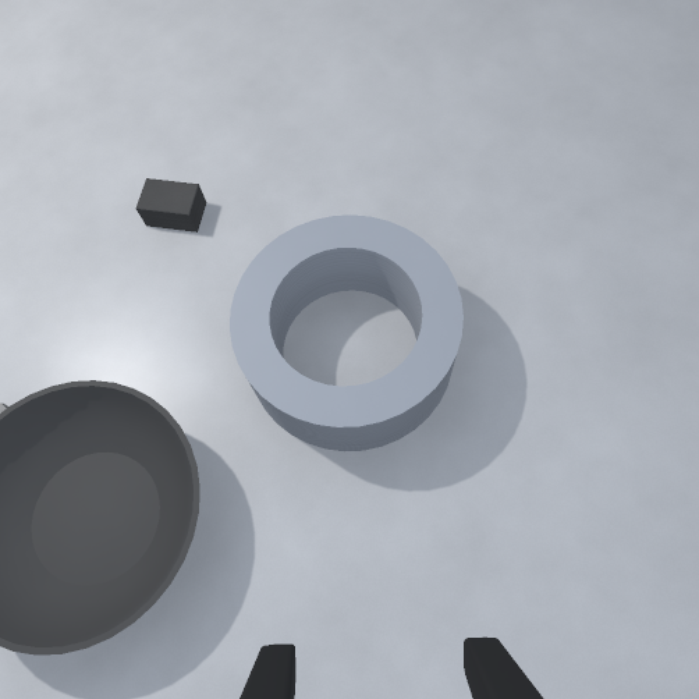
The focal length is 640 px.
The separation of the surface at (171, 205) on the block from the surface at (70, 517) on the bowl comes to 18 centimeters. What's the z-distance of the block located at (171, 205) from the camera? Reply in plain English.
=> The distance between the lens and the block located at (171, 205) is 37.3 centimeters.
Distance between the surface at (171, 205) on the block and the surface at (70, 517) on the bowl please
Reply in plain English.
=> Measured point to point, the surface at (171, 205) on the block and the surface at (70, 517) on the bowl are 18 centimeters apart.
